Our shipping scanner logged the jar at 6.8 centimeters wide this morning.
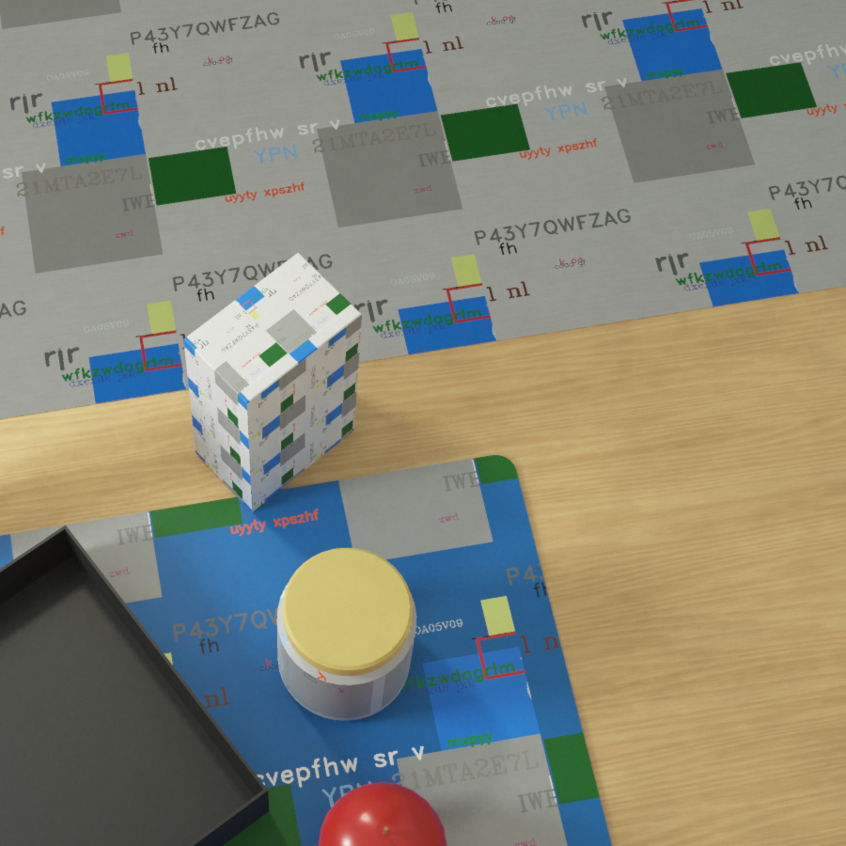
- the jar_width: 6.8 centimeters
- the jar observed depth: 92.5 centimeters
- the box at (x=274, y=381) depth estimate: 92.5 centimeters
